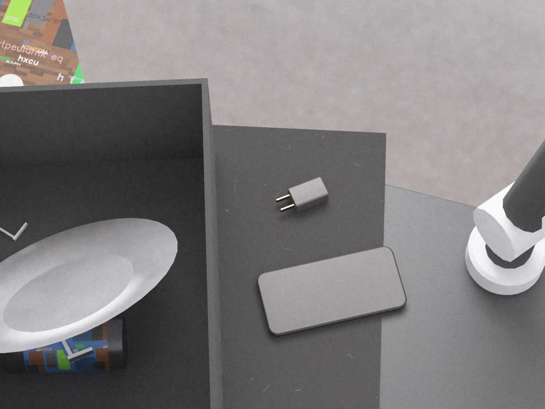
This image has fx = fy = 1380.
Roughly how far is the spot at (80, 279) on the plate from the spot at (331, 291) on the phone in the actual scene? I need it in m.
0.27 m
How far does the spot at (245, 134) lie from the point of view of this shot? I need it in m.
1.57 m
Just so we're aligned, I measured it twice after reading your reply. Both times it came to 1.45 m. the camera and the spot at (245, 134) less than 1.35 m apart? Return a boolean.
false
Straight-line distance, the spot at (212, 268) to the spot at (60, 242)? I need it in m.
0.23 m
